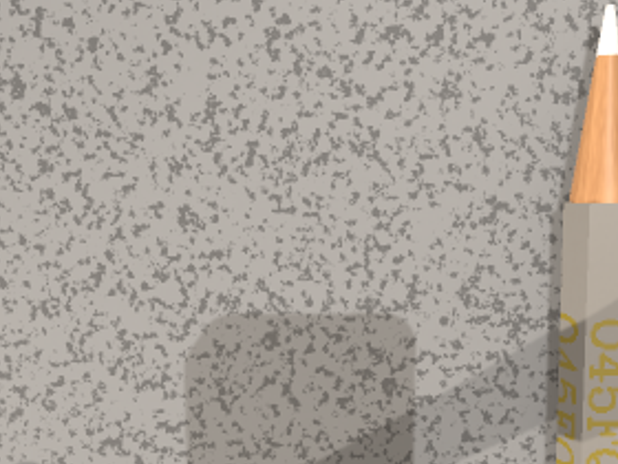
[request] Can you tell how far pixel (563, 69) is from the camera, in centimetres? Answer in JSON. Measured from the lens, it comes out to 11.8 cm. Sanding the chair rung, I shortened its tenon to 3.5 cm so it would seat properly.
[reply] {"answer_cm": 11.8}
